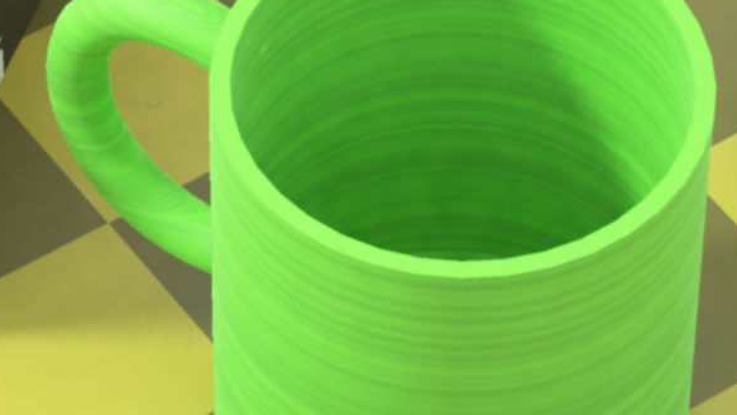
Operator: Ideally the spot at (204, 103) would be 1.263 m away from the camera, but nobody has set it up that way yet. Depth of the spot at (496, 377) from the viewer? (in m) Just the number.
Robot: 0.834
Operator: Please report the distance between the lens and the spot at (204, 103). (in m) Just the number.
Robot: 0.95
